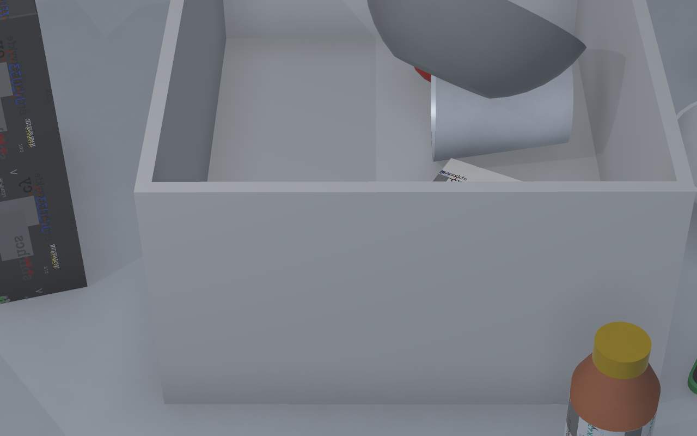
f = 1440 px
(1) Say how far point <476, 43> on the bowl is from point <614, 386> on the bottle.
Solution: 234 millimetres
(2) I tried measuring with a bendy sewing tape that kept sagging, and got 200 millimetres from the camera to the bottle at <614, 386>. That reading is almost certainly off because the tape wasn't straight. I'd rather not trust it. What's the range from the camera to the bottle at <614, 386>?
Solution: 768 millimetres
